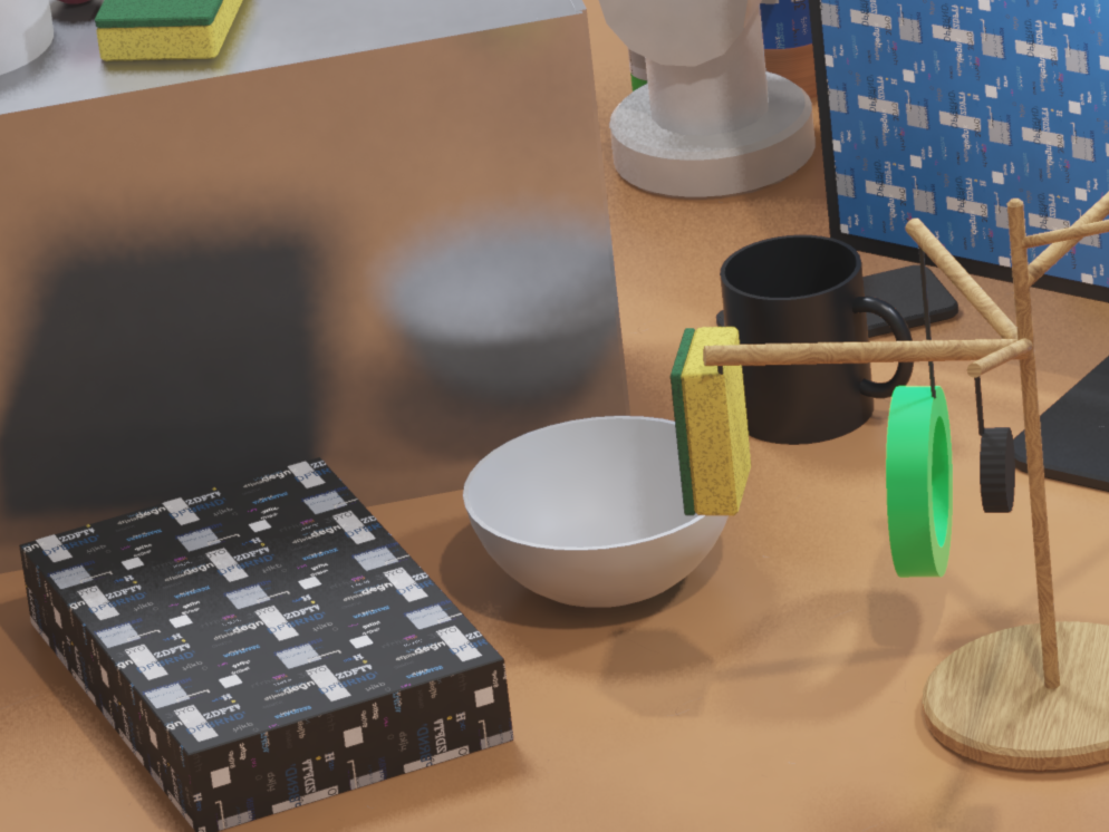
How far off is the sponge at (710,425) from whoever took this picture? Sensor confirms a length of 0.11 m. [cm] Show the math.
Physical span = 11.0 cm (as stated)
Endpoints: (701, 328), (719, 514)
Span in the image = sqrt((719 - 701)^2 + (514 - 328)^2) = 187 px
Focal length ≈ 6970 px
Distance from the camera = focal length * physical span / span in the image = 6970 * 11.0 / 187 = 410.0 cm
